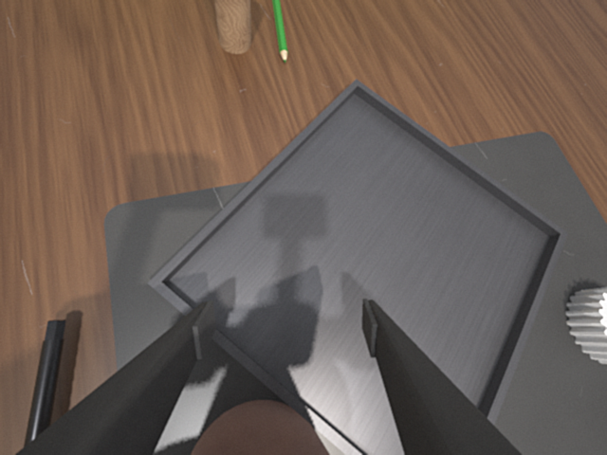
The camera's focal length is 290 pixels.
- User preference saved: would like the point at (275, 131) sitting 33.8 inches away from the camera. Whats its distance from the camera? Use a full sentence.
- The point at (275, 131) has a depth from the camera of 9.4 inches.
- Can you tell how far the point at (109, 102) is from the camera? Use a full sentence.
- Seen from the camera, the point at (109, 102) lies at a depth of 8.7 inches.
